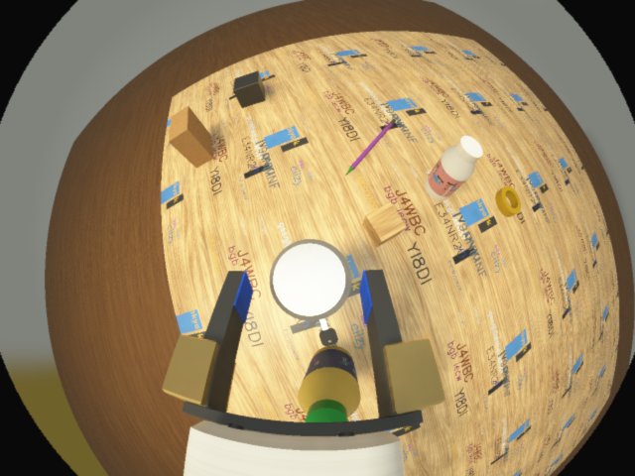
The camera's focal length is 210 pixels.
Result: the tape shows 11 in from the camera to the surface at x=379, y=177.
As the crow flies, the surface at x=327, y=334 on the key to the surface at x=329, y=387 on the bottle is 4 in.
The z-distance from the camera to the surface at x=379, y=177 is 11 in.
